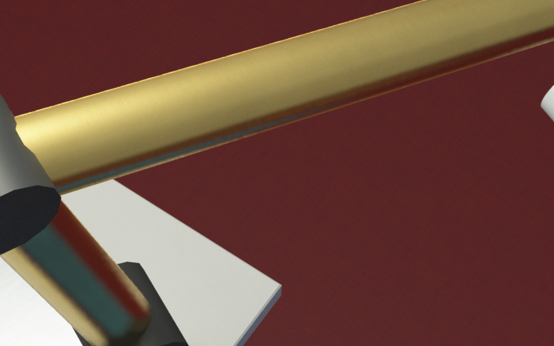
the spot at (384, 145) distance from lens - 2.96 meters
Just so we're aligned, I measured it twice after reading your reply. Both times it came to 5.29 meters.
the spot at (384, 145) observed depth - 5.29 meters
